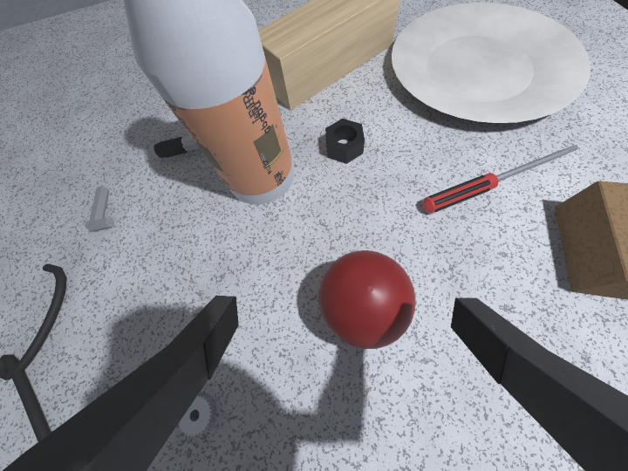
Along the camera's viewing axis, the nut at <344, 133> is 9 inches out.
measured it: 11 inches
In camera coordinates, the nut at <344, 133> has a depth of 11 inches.
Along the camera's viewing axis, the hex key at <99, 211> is 11 inches out.
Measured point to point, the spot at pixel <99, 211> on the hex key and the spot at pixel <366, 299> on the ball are 12 inches apart.
